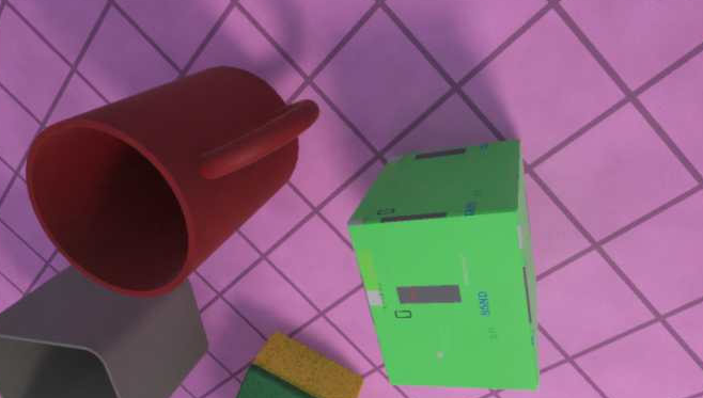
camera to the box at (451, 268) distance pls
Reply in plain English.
The box at (451, 268) is at a depth of 185 millimeters.

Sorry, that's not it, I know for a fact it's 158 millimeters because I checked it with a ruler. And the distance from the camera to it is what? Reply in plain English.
The z-distance from the camera to the box at (451, 268) is 158 millimeters.

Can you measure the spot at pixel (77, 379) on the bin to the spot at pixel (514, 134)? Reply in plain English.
A string stretched from the spot at pixel (77, 379) on the bin to the spot at pixel (514, 134) would measure 287 millimeters.

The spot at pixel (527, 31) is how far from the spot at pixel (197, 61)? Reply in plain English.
The spot at pixel (197, 61) and the spot at pixel (527, 31) are 141 millimeters apart.

